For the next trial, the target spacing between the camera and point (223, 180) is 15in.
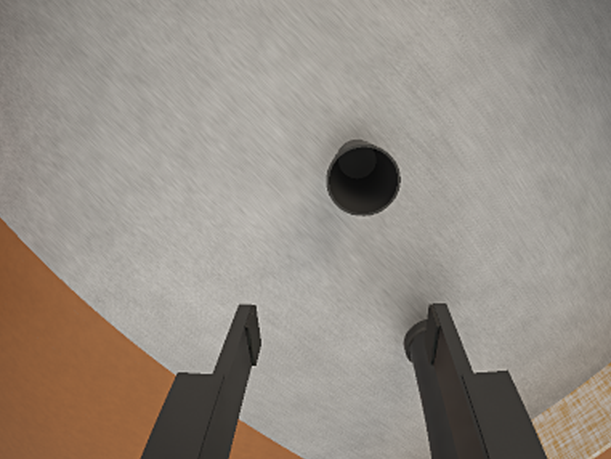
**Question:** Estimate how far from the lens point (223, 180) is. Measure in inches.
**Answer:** Approx. 20.5in.

